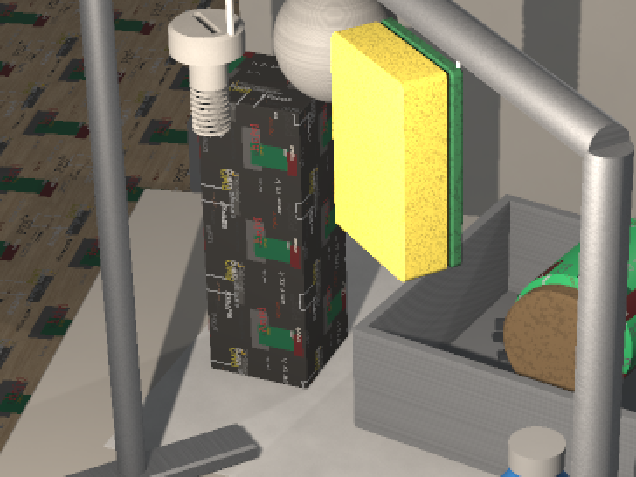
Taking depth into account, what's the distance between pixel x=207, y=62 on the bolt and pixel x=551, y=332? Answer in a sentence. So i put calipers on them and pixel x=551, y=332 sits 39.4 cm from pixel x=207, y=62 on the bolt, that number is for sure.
I get 39.4 cm.

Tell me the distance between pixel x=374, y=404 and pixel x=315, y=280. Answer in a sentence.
It comes to 9.3 cm.

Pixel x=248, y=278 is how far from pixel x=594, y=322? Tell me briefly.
Straight line: 68.4 cm.

